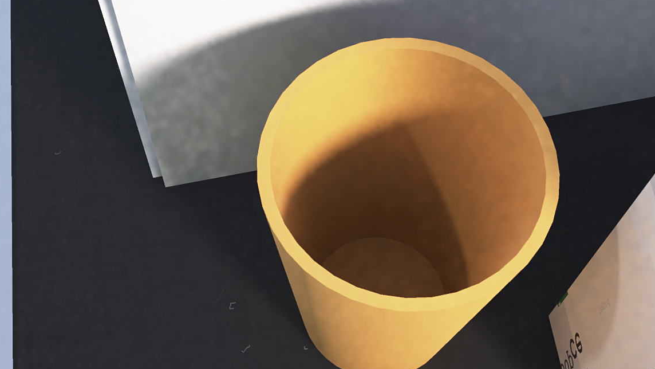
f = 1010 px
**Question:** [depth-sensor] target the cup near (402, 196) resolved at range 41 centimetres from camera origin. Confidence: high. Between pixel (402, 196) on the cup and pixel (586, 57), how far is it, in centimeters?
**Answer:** 10.1 centimetres

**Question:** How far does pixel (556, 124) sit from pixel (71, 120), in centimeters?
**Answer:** 22.6 centimetres

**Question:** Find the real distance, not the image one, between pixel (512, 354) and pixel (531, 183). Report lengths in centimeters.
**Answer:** 12.6 centimetres

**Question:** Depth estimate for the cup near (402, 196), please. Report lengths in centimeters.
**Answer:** 41 centimetres

